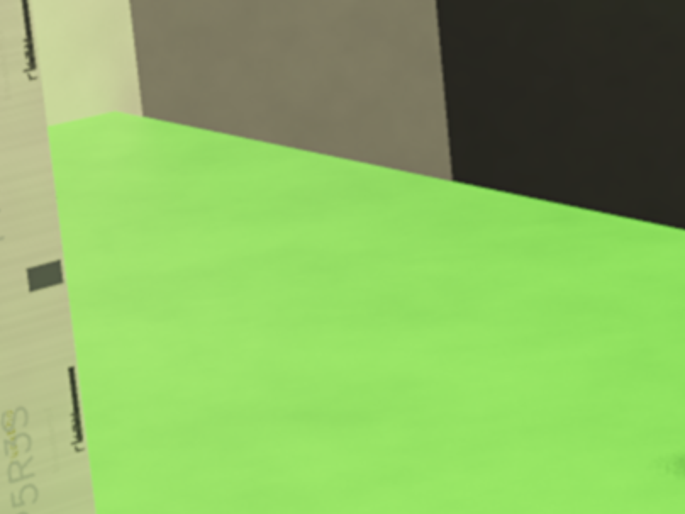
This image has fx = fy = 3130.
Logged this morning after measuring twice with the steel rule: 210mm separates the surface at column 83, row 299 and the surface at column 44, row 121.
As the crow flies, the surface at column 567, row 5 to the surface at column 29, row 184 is 456mm.
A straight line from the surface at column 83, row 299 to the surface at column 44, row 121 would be 210mm long.
